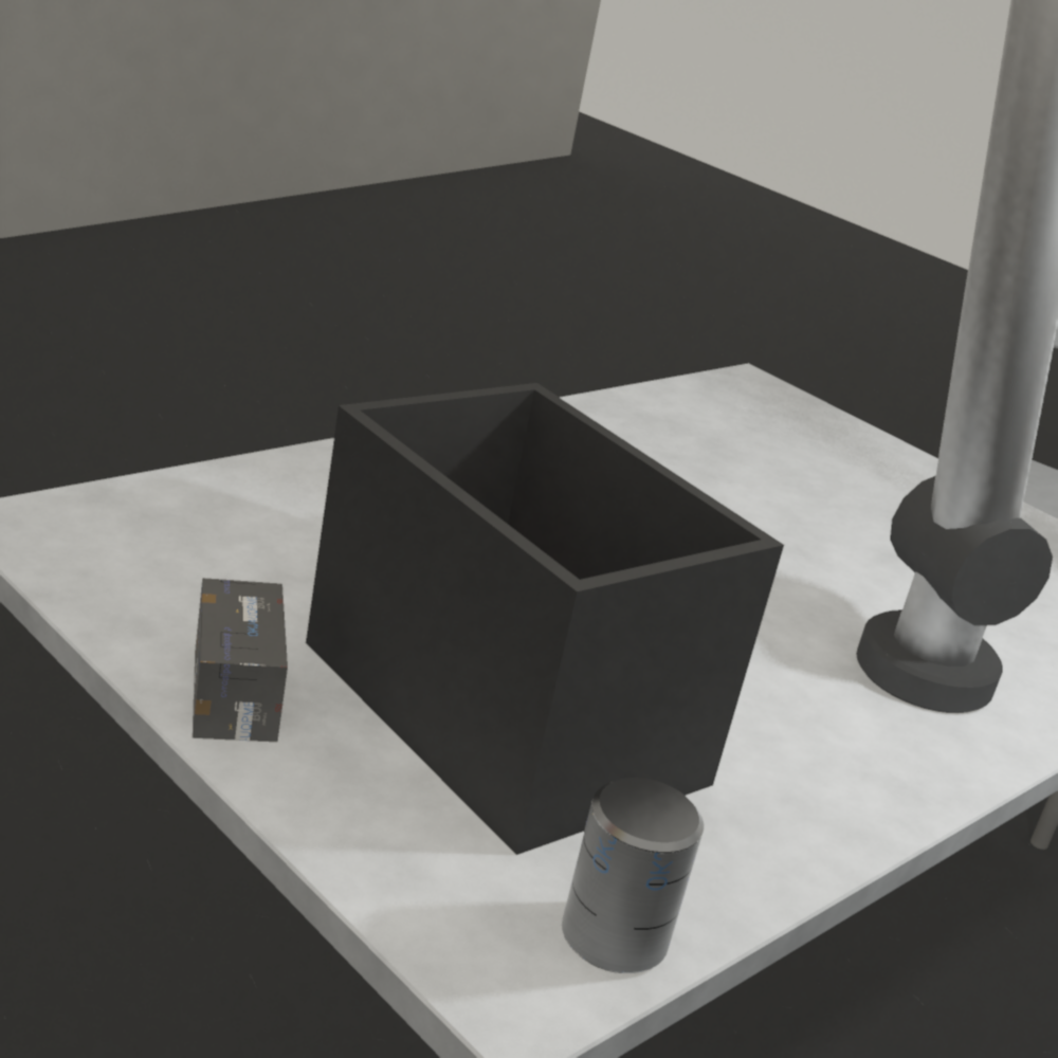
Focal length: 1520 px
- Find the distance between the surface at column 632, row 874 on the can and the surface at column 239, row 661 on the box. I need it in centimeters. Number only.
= 34.1
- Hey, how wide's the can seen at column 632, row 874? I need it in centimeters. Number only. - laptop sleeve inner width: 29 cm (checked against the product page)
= 7.3
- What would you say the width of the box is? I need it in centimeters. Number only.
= 6.7
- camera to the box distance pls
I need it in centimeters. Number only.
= 111.7
